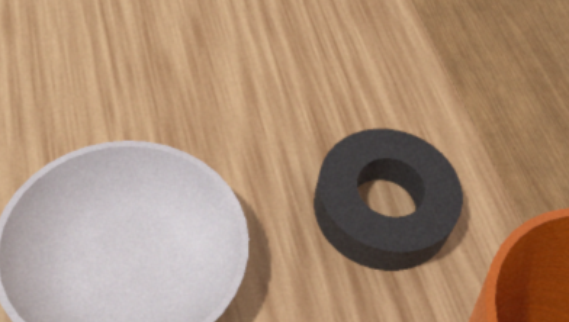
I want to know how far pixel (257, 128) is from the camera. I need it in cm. ~37.4 centimetres.
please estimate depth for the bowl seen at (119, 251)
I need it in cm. ~32.3 centimetres.
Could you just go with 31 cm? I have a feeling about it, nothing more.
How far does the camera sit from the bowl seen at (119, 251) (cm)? ~32.3 centimetres.
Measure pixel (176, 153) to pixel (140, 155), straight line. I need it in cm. ~1.7 centimetres.
